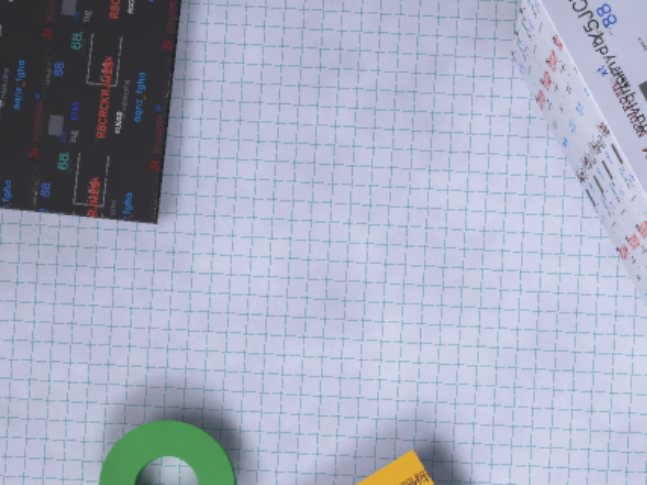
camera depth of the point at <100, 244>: 6.1 feet
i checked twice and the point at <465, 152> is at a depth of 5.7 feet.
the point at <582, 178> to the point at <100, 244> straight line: 0.8 feet
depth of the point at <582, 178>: 5.6 feet
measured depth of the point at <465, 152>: 5.7 feet
